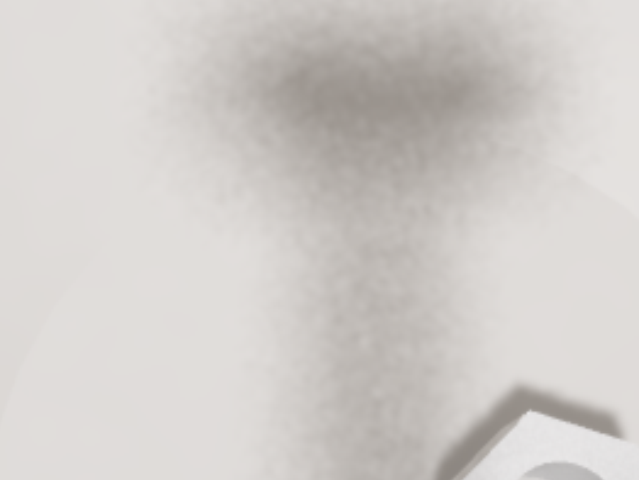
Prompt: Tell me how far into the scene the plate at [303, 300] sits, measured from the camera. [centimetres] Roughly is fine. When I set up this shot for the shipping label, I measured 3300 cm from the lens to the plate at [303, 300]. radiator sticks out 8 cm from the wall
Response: That 3300 cm doesn't fit this picture. I'd estimate 20 cm.

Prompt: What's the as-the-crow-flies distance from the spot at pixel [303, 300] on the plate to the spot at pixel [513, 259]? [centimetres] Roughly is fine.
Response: 4 cm

